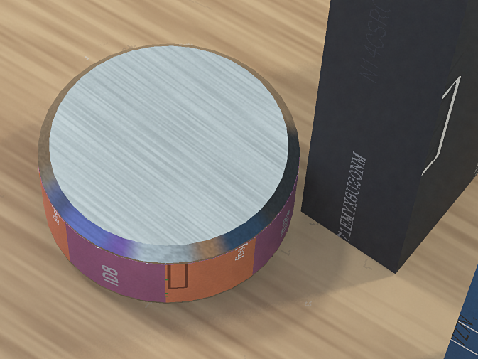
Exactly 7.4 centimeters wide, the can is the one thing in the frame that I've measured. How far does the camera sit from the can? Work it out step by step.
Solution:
Real size ≈ 7.4 cm (your figure)
Edge pixels: (37, 161), (296, 185)
Size in the image = √((296 − 37)² + (185 − 161)²) = 260 px
Focal length ≈ 1480 px
Distance = focal length × real size ÷ size in the image = 1480 × 7.4 ÷ 260 = 42.1 cm
